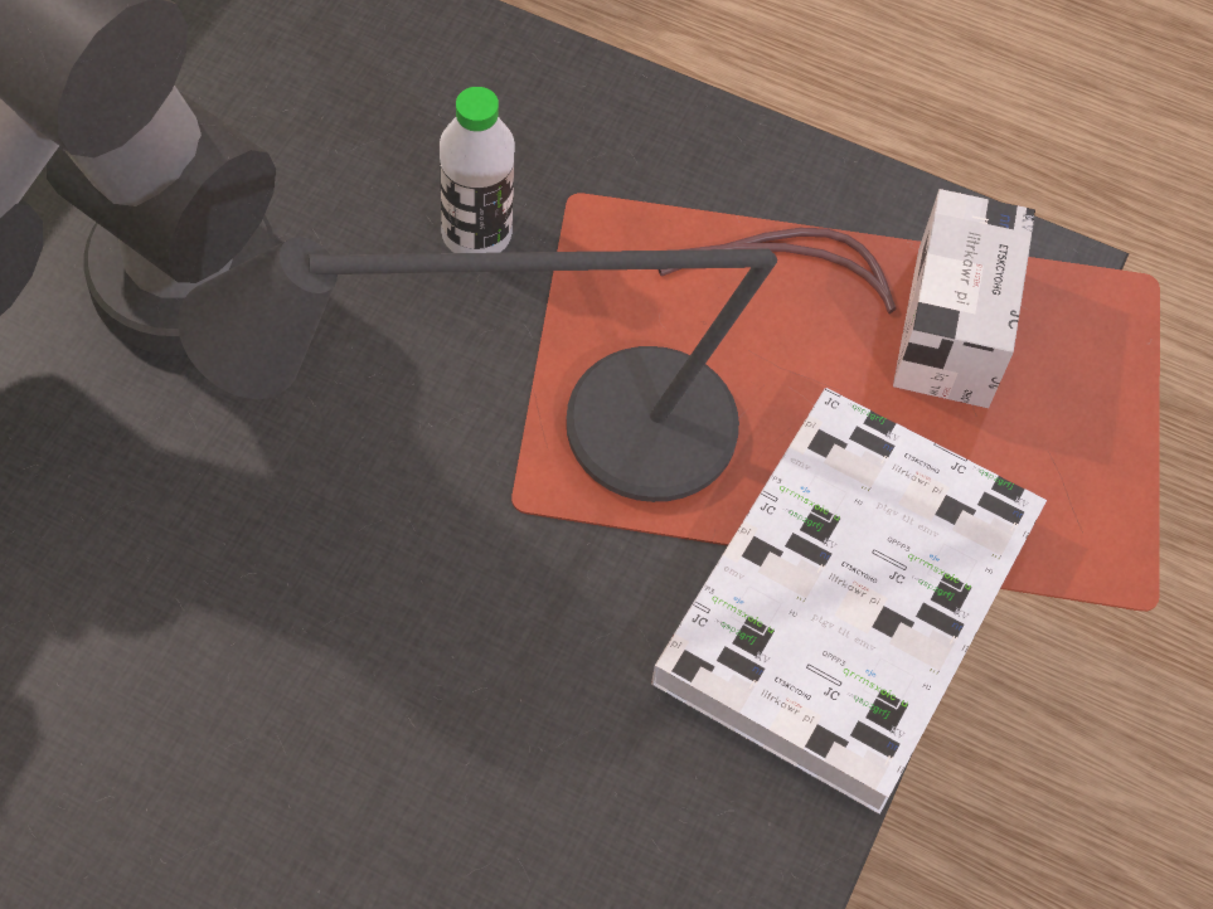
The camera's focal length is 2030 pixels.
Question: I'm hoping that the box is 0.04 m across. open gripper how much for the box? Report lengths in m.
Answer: About 0.08 m.

